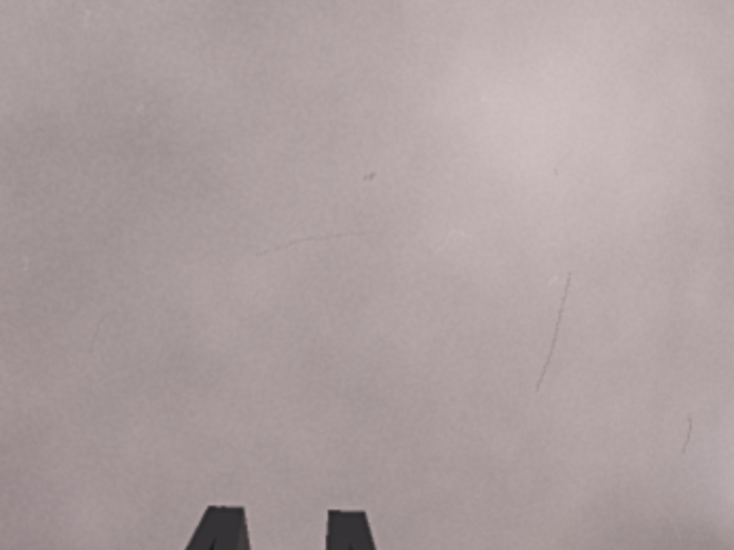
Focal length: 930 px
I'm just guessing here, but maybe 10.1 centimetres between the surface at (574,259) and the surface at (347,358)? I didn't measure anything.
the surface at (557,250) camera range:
18.7 centimetres
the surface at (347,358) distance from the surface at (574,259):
5.2 centimetres
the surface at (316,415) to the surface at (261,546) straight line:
2.8 centimetres
